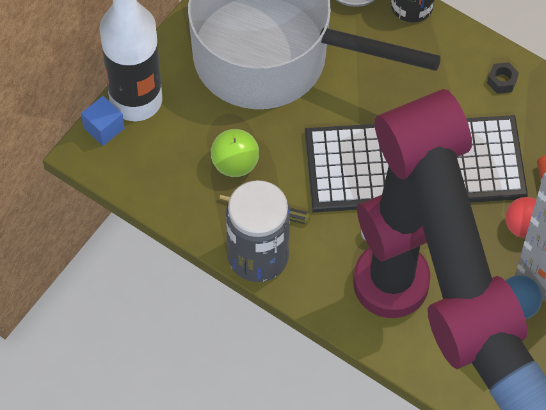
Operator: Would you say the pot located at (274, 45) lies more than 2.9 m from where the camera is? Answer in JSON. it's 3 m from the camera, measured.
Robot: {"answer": true}
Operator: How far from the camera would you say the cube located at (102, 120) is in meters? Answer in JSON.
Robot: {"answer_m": 2.9}
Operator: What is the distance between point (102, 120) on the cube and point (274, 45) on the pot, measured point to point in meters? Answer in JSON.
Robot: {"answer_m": 0.3}
